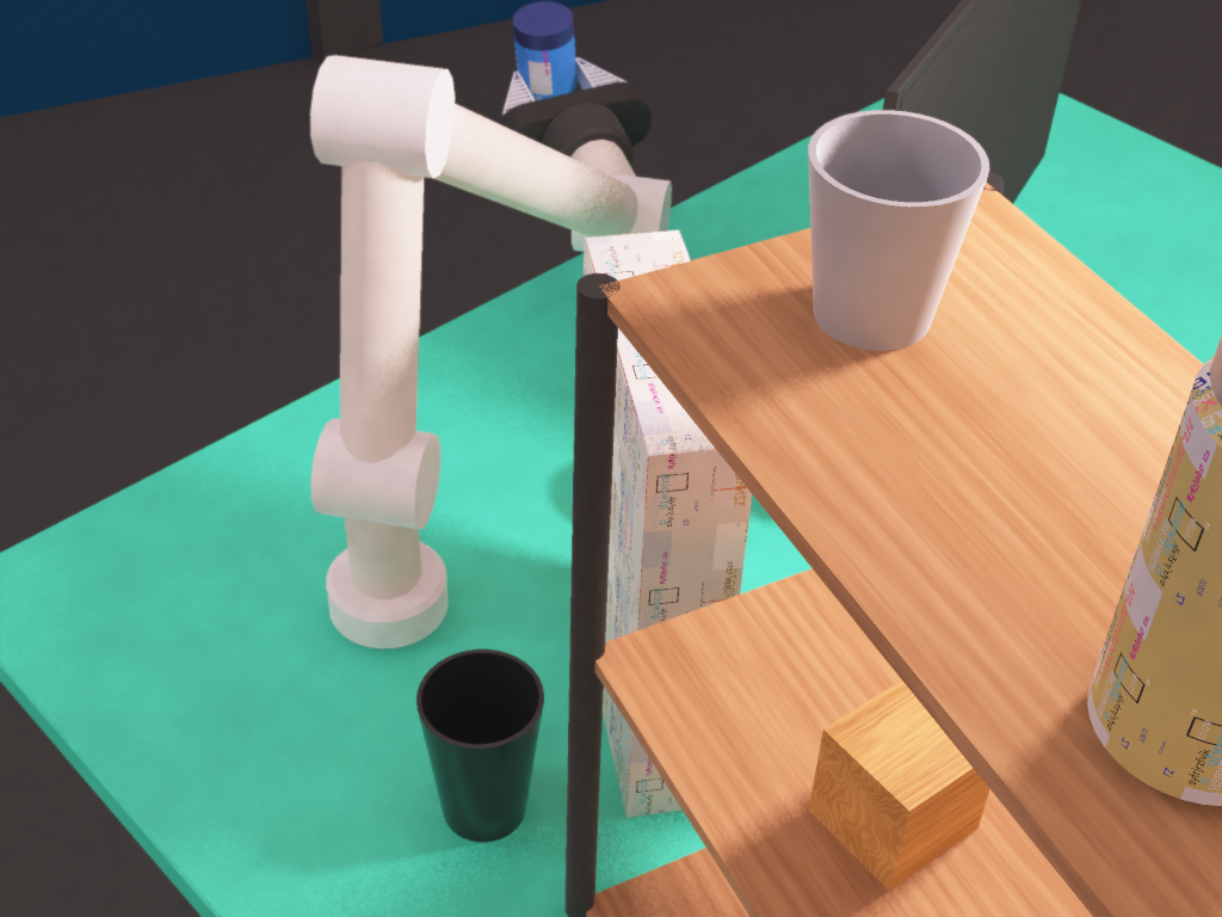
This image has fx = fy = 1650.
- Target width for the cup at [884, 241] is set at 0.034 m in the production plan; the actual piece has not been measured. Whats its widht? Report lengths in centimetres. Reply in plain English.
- Somewhere near 5.9 cm.
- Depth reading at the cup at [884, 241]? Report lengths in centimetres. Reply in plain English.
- Roughly 61.9 cm.
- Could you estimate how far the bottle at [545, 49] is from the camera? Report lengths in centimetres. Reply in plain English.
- Close to 140.6 cm.
